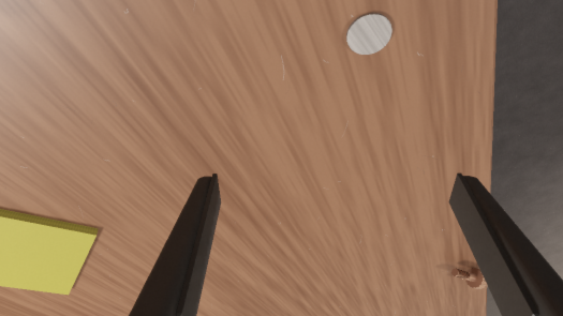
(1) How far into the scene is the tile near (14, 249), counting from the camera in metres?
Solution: 0.295
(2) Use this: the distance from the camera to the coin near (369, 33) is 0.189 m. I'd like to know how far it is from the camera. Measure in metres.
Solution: 0.189
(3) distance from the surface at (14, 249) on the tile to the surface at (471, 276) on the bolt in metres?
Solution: 0.385
